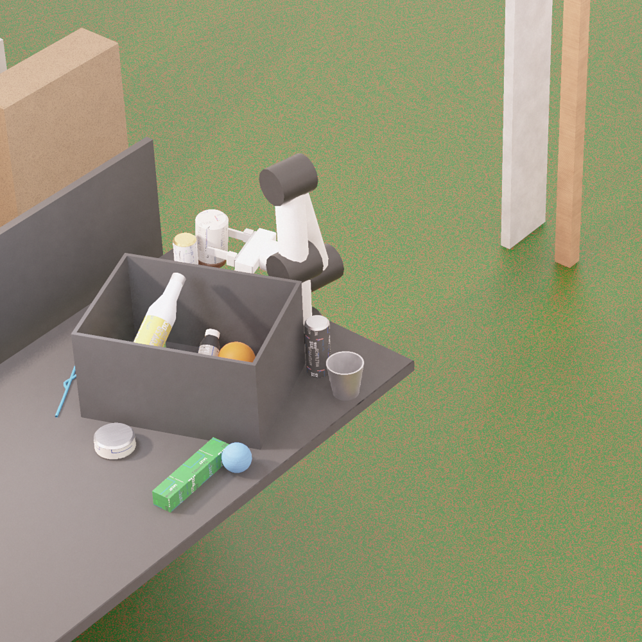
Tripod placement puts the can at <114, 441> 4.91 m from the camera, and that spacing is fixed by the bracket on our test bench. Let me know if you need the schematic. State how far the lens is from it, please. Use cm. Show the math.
Distance ≈ 491.0 cm (your figure)
There's nothing to calculate: the depth is 491.0 cm.
